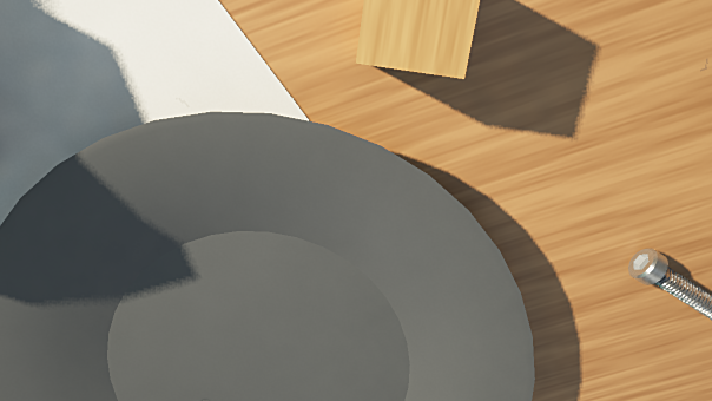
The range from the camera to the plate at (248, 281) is 7.6 inches.
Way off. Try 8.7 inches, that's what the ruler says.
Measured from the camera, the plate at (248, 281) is 8.7 inches away.
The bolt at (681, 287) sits 8.4 inches from the camera.
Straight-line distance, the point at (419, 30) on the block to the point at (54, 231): 6.1 inches.
